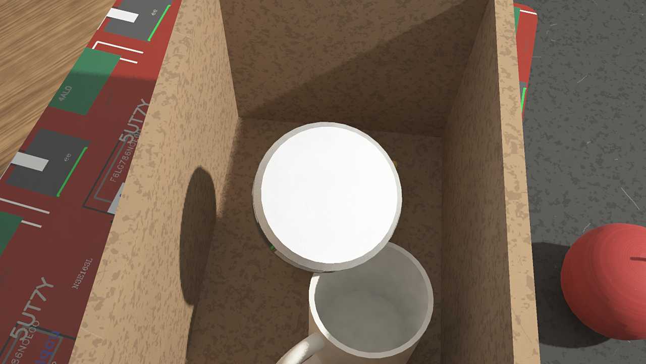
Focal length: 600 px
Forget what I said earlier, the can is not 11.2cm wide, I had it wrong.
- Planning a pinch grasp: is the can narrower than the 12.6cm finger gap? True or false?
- true
